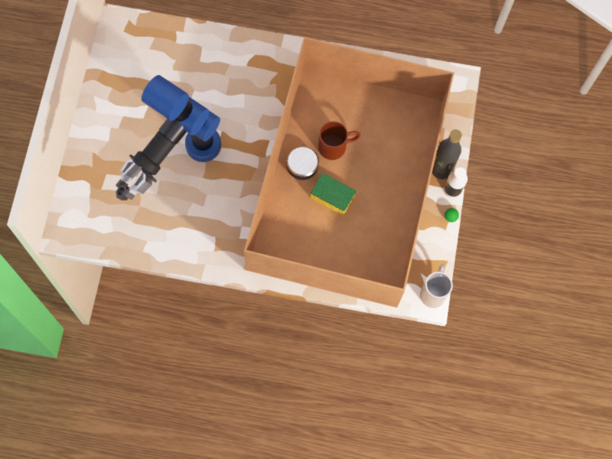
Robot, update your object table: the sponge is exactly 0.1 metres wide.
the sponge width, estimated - 0.1 metres
